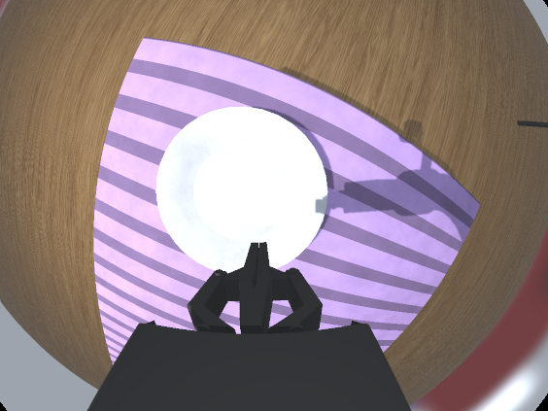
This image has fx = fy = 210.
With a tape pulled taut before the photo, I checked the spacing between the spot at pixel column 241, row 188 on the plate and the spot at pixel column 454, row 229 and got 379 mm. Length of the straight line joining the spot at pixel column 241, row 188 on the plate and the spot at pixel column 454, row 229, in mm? 379 mm
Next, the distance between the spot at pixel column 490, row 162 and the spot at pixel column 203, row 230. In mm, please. About 1648 mm
